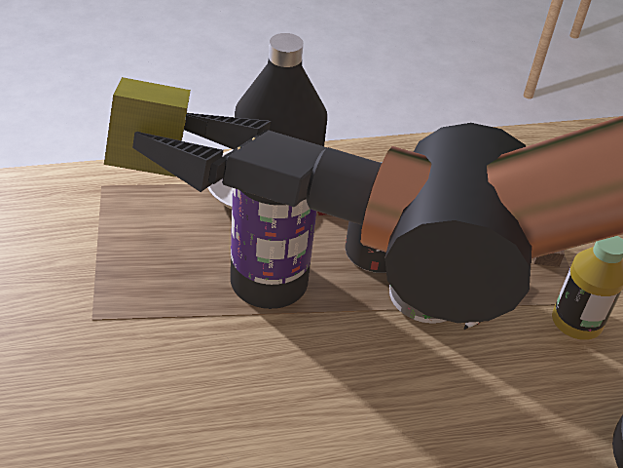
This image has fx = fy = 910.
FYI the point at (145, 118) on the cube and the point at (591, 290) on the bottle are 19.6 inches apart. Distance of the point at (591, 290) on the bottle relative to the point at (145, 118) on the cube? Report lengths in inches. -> 19.6
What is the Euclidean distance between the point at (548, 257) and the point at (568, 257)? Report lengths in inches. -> 1.5
